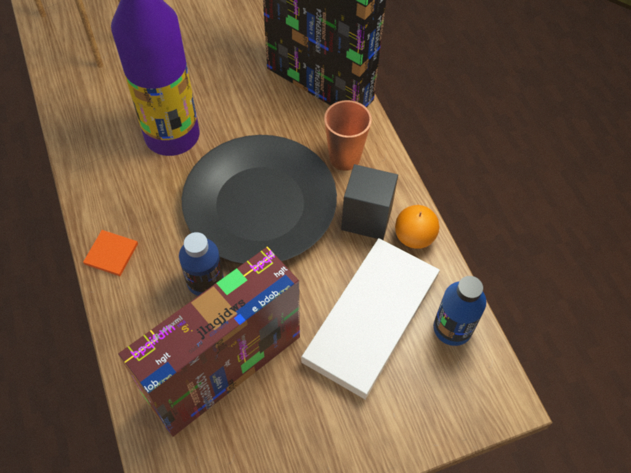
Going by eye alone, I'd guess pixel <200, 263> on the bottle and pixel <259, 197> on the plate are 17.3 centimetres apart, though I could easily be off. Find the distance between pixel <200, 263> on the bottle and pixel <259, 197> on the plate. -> 18.8 centimetres.
